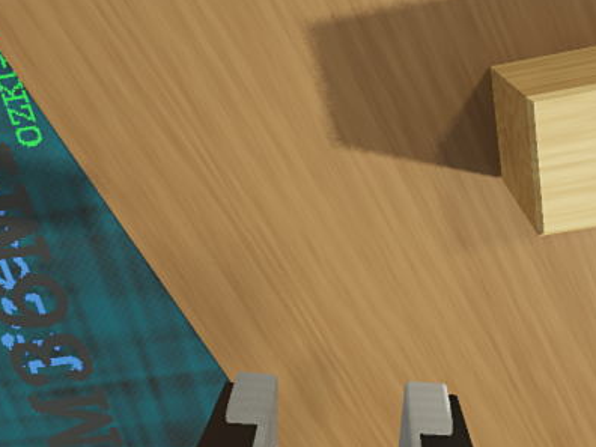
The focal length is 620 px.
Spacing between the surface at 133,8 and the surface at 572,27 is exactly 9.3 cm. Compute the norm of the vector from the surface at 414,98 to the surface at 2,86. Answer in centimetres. 9.3 cm
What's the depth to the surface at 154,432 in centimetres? It's 18.1 cm away.
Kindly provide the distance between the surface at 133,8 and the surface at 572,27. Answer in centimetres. 9.3 cm
